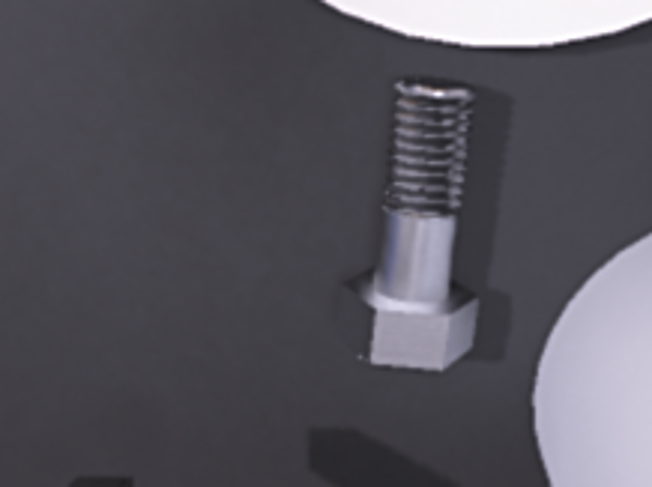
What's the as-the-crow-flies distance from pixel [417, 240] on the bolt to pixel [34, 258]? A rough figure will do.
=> 9 centimetres
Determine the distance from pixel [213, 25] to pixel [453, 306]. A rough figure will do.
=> 7 centimetres
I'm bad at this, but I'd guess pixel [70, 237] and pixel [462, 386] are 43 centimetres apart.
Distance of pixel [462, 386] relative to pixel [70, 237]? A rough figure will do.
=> 9 centimetres
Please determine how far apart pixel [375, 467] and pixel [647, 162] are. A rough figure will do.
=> 9 centimetres
